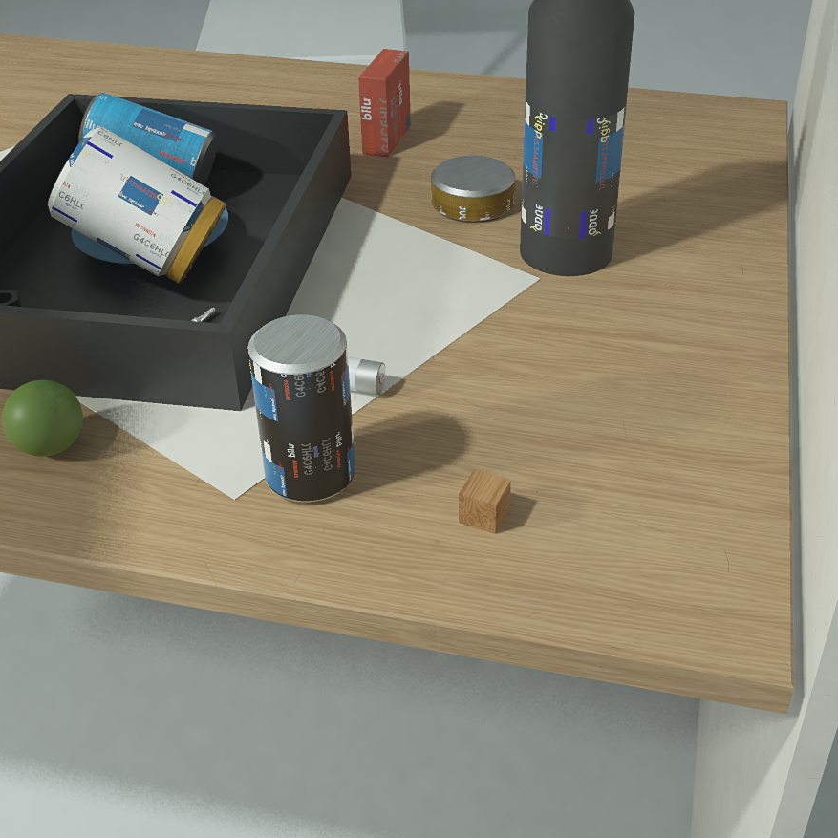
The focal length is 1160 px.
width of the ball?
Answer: 2.2 inches
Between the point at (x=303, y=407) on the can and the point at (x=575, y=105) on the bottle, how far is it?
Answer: 14.7 inches
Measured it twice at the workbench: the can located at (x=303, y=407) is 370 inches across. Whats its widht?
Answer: About 2.5 inches, going by the photo. Is 370 inches a typo?
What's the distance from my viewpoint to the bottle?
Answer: 38.2 inches
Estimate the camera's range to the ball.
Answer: 32.9 inches
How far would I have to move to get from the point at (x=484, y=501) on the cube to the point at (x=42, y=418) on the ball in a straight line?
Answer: 12.8 inches
